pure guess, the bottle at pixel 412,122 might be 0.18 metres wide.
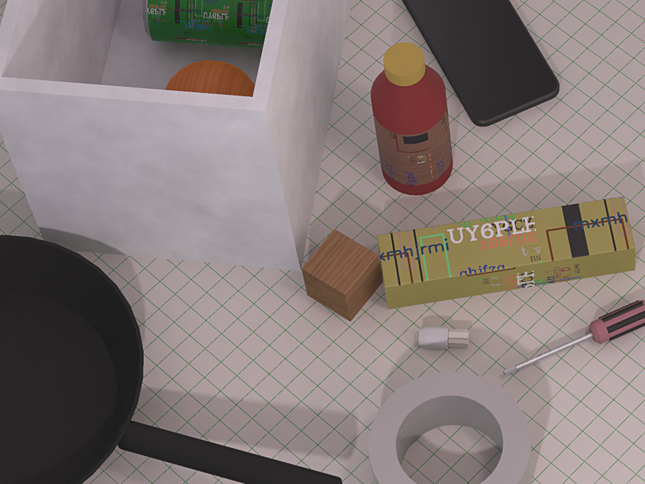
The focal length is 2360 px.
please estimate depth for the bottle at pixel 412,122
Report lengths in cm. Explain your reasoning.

Physical size ≈ 5.5 cm
Edge pixels: (374, 123), (447, 114)
Size in the image = sqrt((447 - 374)^2 + (123 - 114)^2) = 74 px
Distance = focal length * physical size / size in the image = 2360 * 5.5 / 74 = 175.4 cm
